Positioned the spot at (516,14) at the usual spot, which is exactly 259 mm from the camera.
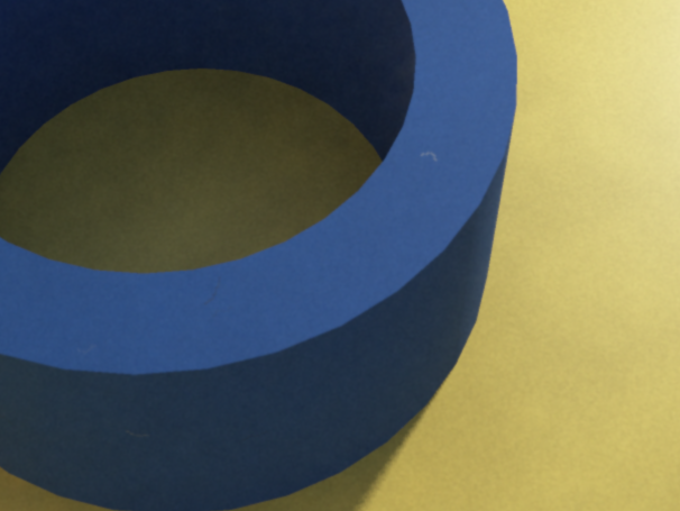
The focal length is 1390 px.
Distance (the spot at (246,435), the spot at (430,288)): 32 mm.
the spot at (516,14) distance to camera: 259 mm.
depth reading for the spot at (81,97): 248 mm.
